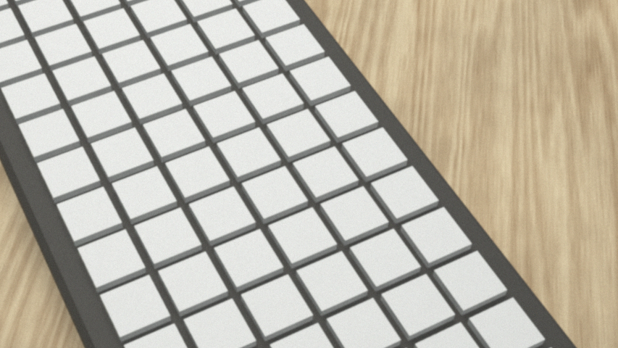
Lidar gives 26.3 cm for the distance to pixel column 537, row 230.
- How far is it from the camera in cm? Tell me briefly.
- It's 26.3 cm away.
